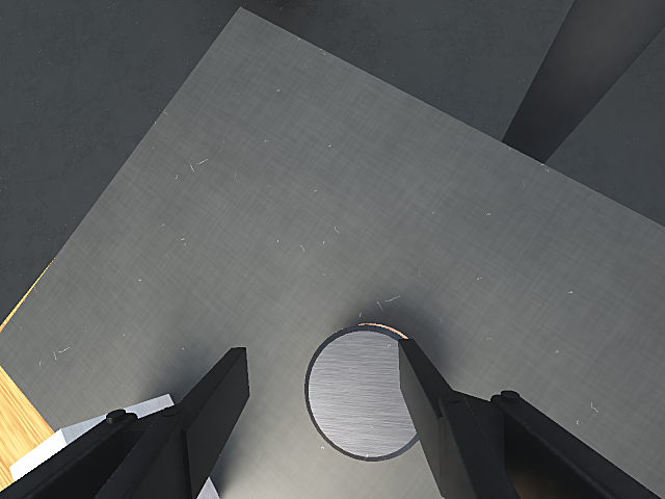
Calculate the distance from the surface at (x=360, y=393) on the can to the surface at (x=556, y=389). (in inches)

About 5.2 inches

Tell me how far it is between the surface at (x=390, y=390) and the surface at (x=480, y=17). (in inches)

About 44.9 inches

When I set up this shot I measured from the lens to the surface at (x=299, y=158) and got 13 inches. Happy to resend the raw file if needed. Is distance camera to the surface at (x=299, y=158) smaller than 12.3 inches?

Nope

